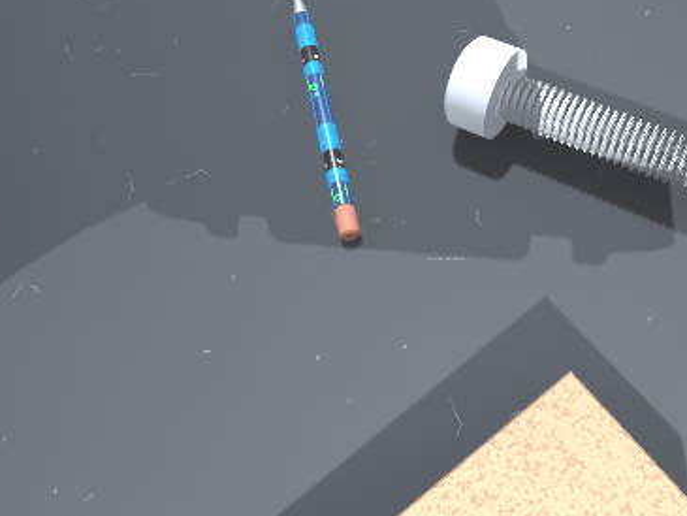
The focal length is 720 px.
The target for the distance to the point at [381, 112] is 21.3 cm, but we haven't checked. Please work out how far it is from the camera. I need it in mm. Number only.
322
